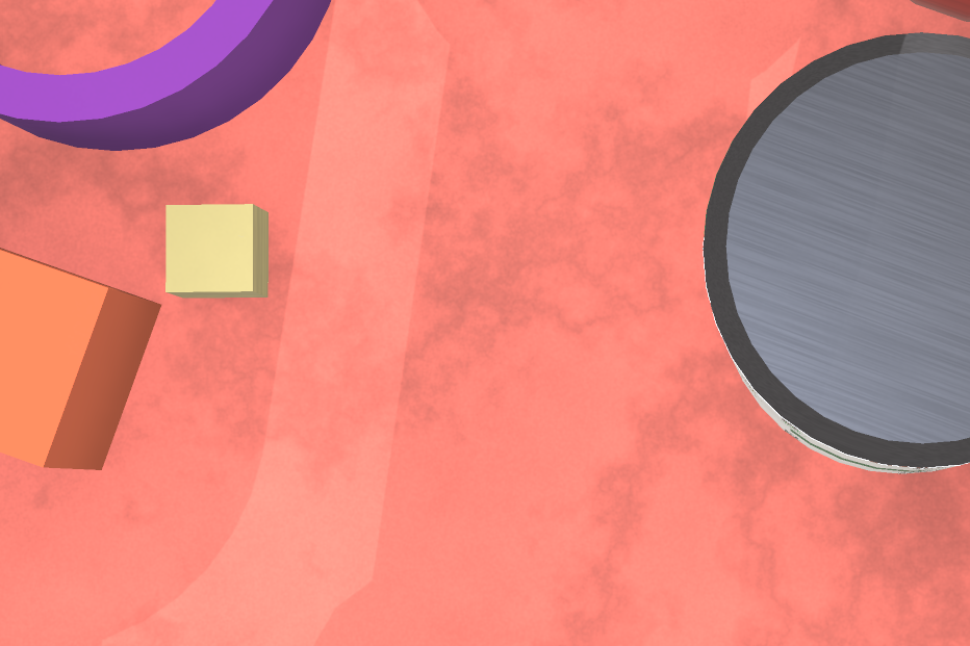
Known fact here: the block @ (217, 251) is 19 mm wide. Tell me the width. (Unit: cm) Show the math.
Real span = 1.9 cm, as given
No estimate is needed, so the answer is 1.9 cm.
